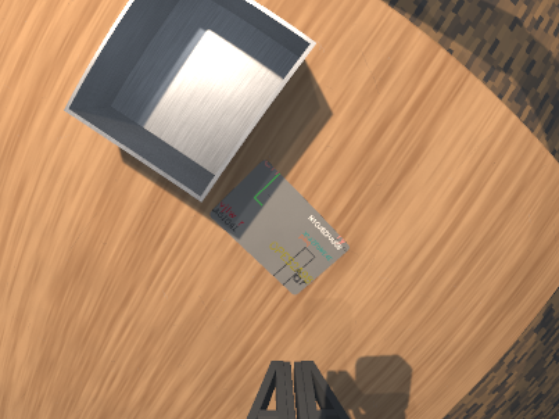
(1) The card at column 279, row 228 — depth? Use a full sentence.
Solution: The z-distance from the camera to the card at column 279, row 228 is 27.3 cm.
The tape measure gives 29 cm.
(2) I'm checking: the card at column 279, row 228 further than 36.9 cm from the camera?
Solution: Nope.
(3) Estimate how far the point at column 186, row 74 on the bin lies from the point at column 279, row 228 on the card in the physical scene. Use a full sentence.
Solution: A string stretched from the point at column 279, row 228 on the card to the point at column 186, row 74 on the bin would measure 12.7 cm.
